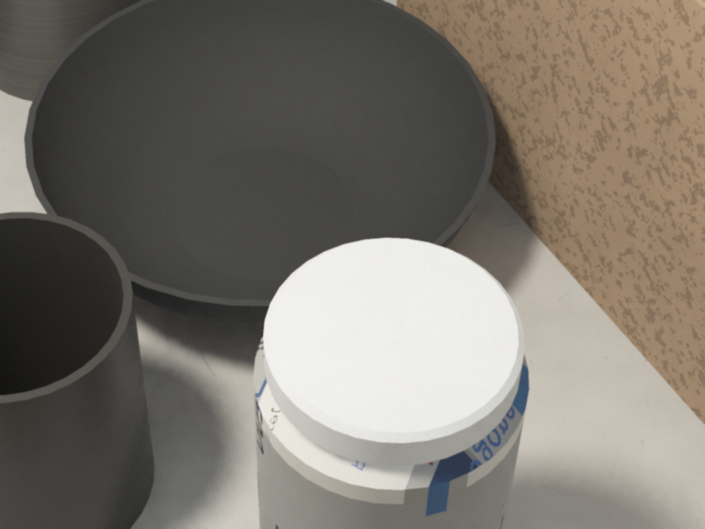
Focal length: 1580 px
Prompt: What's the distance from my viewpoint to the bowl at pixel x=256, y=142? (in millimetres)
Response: 704mm.

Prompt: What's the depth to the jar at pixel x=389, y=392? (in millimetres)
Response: The camera is 436mm from the jar at pixel x=389, y=392.

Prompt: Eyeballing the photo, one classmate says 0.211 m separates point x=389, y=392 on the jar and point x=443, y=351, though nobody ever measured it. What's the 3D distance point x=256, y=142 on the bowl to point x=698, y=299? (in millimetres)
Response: roughly 219mm

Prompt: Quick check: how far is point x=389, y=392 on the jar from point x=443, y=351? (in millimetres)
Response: That's roughly 21mm.

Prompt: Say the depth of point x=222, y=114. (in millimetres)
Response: It's about 708mm away.

